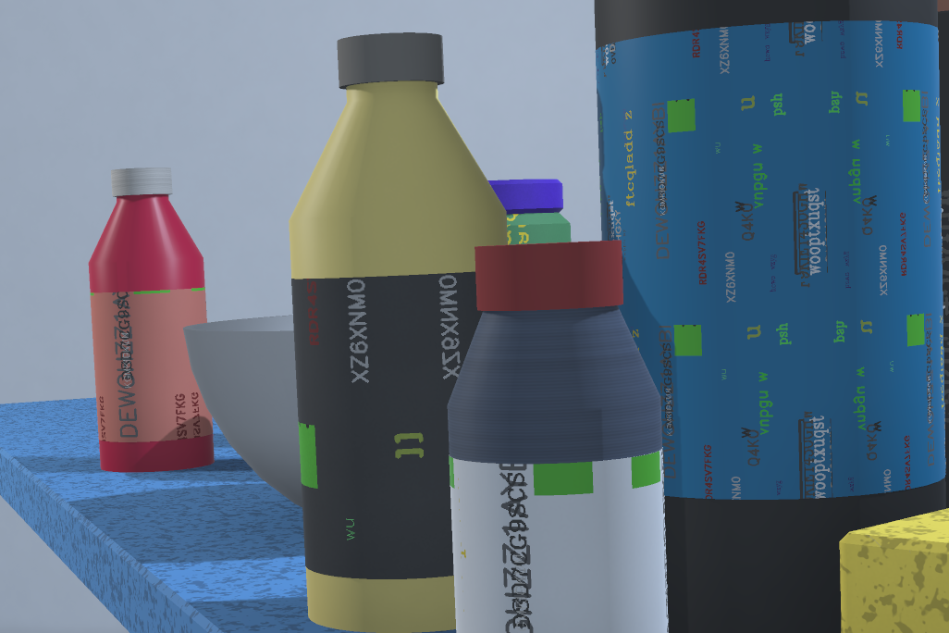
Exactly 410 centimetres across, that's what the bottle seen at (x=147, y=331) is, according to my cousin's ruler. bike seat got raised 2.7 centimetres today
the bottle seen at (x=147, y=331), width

I think there's been a mix-up: it looks like 5.7 centimetres, not 410 centimetres.

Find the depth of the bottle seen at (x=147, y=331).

Approx. 90.5 centimetres

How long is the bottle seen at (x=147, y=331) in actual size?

Approx. 15 centimetres

